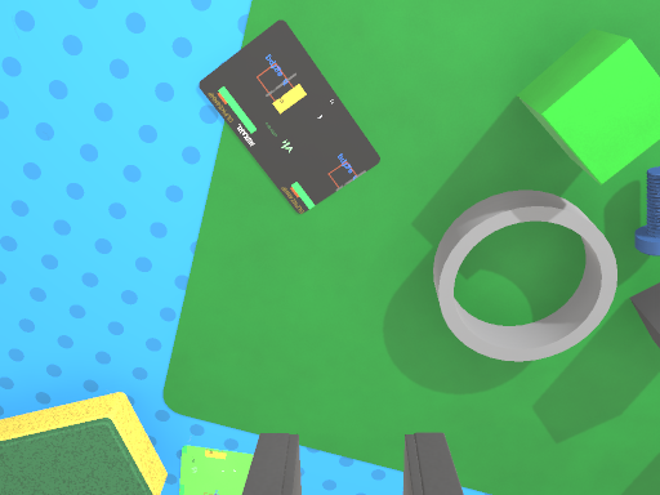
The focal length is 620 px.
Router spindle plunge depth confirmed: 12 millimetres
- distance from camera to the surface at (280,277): 351 millimetres
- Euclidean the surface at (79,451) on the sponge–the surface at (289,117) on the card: 237 millimetres
